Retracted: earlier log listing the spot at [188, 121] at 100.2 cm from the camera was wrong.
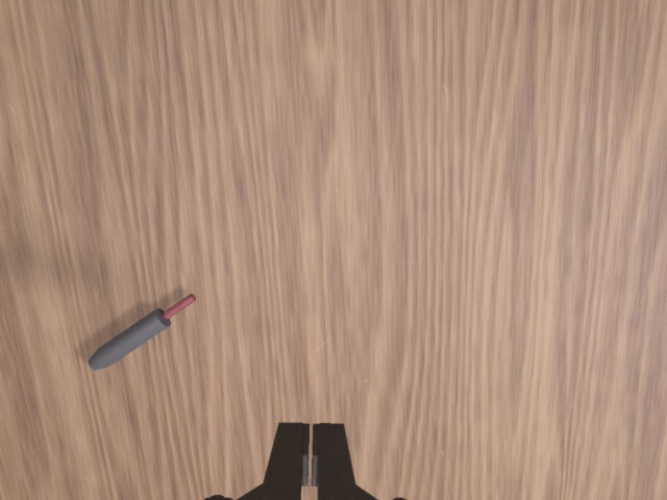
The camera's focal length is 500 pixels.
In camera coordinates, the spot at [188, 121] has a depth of 21.8 cm.
